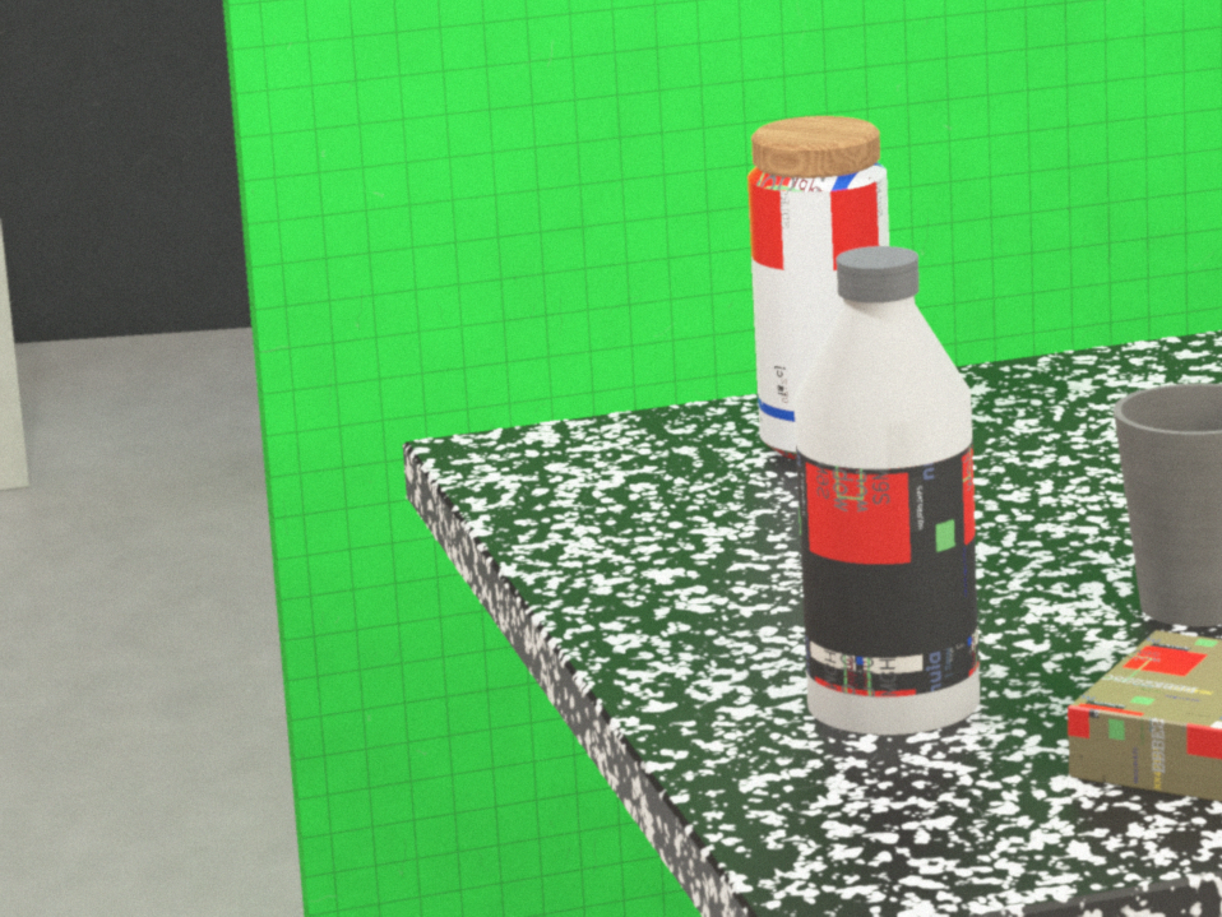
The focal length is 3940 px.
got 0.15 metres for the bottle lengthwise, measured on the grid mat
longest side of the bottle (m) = 0.15
